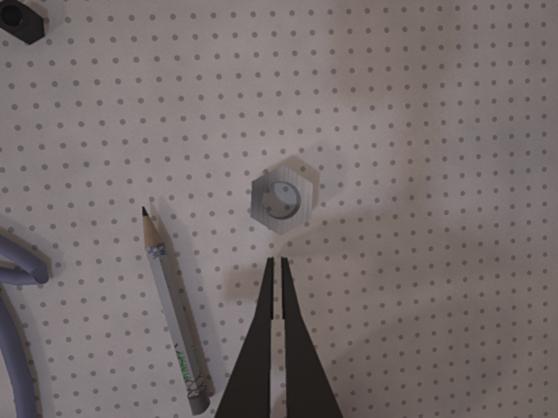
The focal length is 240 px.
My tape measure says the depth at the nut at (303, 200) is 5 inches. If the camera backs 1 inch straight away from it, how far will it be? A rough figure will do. 6 inches
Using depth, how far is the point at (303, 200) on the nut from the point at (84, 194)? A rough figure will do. 5 inches
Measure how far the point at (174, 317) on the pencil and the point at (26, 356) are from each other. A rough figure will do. 4 inches
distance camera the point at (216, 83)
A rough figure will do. 5 inches
